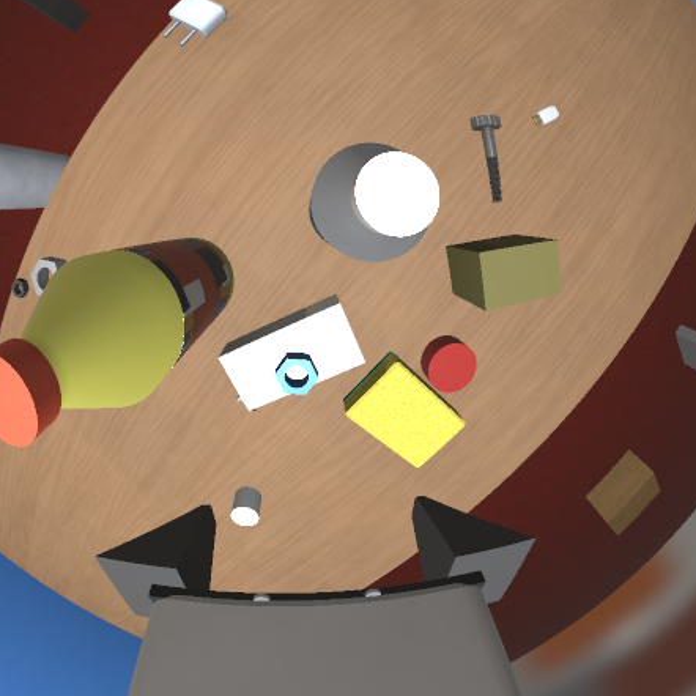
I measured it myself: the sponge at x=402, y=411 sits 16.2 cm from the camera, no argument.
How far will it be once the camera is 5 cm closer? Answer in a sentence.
That would be 11.2 cm.
